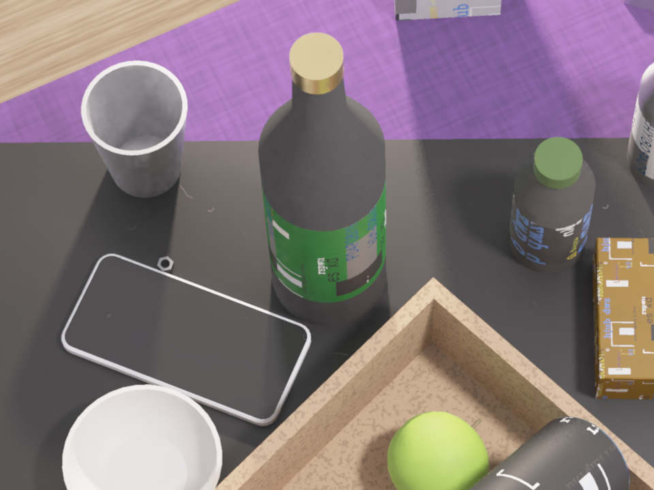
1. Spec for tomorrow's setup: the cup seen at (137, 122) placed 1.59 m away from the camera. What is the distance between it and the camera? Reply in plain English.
The camera is separated from the cup seen at (137, 122) by 1.68 m.
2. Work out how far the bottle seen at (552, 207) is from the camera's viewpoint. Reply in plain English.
The range from the camera to the bottle seen at (552, 207) is 1.57 m.
